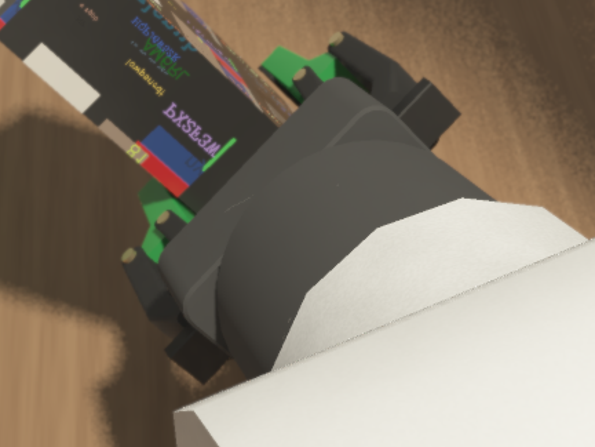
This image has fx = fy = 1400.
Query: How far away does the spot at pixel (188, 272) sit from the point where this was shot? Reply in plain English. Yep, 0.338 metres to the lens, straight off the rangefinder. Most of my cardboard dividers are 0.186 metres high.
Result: That's 0.338 metres.
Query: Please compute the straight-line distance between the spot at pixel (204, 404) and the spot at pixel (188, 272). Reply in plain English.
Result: 0.134 metres
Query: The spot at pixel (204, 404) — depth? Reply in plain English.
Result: It's 0.206 metres away.
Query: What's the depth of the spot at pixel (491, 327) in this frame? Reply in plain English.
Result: 0.203 metres.
